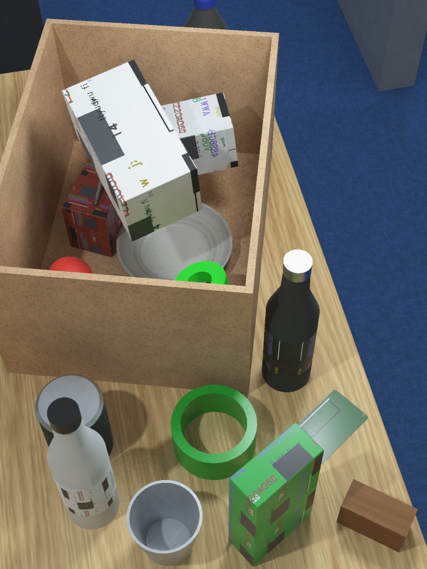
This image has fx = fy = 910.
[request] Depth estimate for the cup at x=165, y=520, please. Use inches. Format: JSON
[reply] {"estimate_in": 40.1}
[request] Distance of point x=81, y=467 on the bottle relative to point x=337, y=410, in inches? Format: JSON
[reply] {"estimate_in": 13.6}
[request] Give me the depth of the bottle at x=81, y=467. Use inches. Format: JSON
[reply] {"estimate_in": 35.2}
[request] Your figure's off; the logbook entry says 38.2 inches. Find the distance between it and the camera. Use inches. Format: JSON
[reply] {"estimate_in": 38.2}
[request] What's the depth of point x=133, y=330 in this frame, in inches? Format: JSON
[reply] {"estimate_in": 43.4}
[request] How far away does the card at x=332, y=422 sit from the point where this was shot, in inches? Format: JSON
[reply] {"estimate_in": 46.4}
